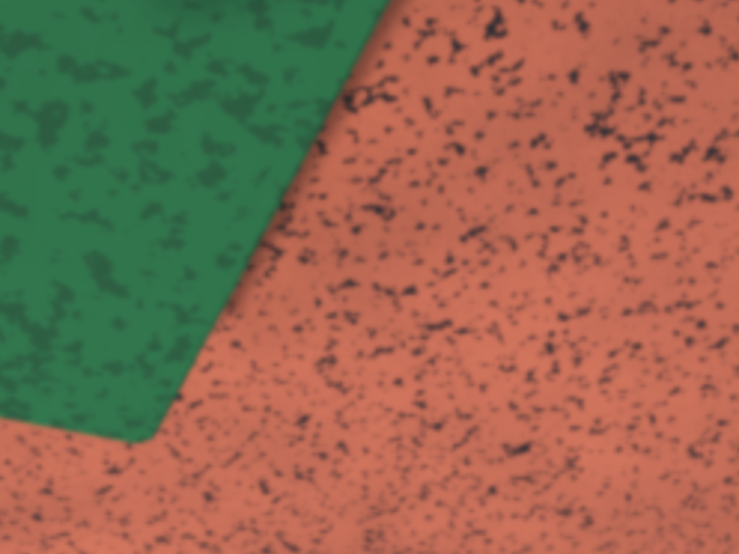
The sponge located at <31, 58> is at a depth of 0.146 m.
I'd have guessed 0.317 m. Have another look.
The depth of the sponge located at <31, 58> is 0.146 m.
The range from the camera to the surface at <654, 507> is 0.284 m.
